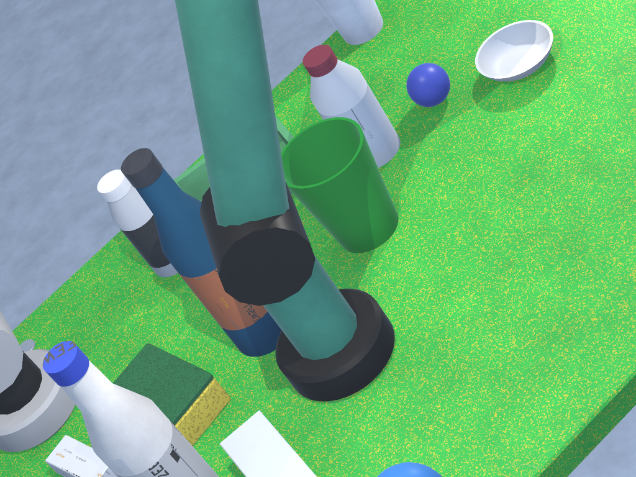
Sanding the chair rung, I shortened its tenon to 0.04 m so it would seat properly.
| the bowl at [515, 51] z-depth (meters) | 1.5 |
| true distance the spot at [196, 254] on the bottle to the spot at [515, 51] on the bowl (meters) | 0.4 |
